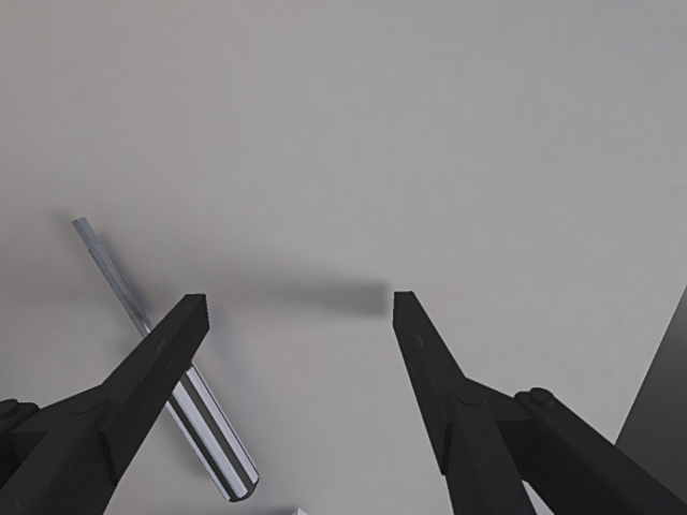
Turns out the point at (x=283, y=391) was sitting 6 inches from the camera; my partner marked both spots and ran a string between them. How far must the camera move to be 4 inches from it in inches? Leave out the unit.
2
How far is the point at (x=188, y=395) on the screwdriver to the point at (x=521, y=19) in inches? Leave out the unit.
6.5
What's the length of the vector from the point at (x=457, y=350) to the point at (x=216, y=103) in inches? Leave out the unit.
4.8
